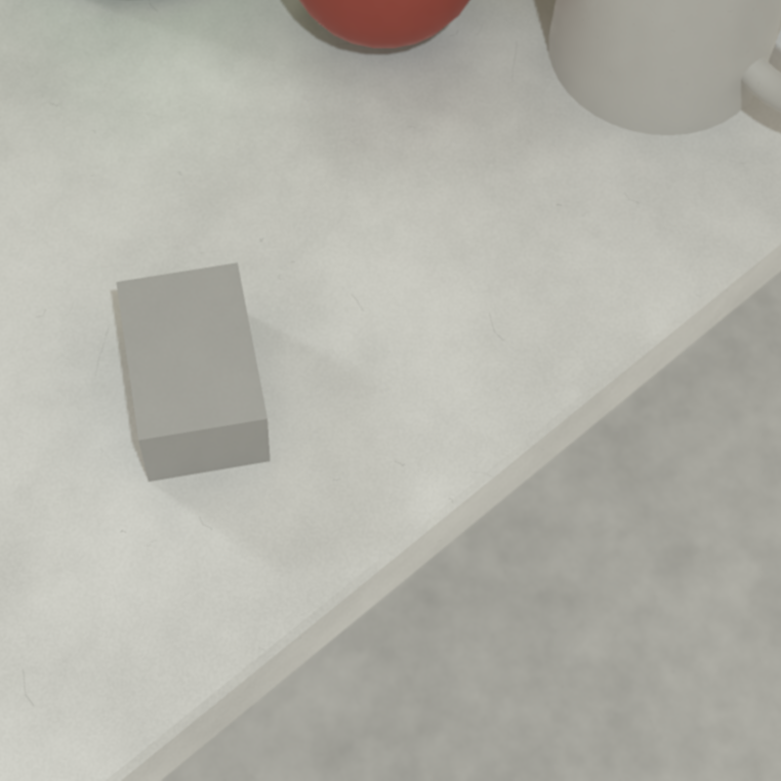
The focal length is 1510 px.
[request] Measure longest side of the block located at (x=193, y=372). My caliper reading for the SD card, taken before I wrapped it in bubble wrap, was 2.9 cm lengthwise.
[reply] About 5.7 cm.
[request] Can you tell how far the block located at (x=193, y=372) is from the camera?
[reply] That's 41.2 cm.
